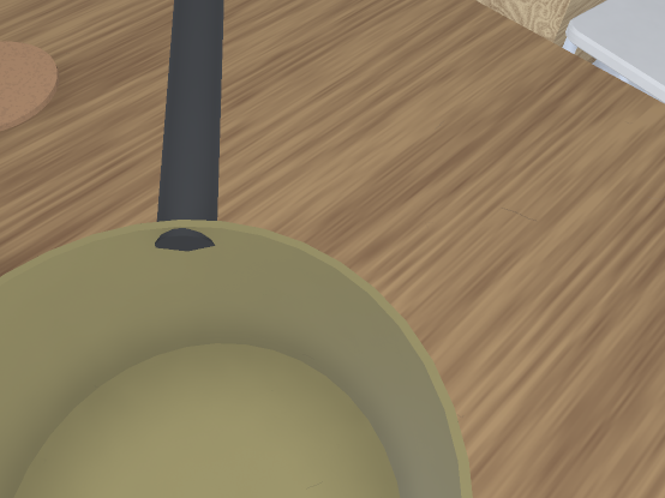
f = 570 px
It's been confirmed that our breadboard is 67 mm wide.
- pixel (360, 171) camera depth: 338 mm
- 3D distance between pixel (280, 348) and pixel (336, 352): 40 mm
